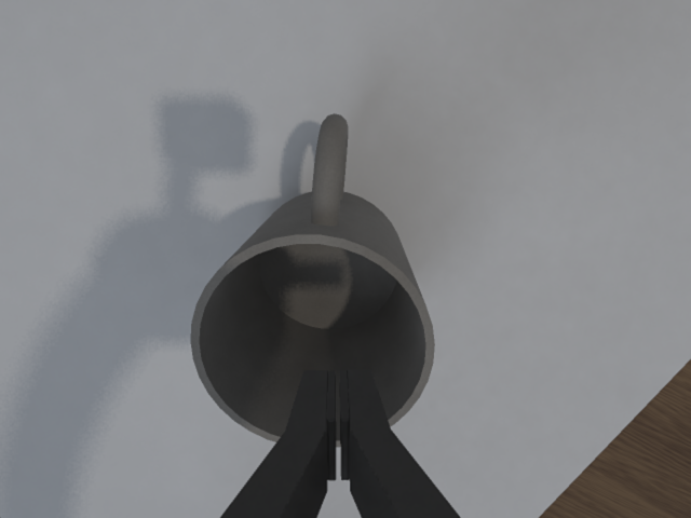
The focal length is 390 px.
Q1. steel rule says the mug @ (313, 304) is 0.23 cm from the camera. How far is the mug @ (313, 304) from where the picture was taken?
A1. I think there's been a mix-up: it looks like 0.226 meters, not 0.23 cm.

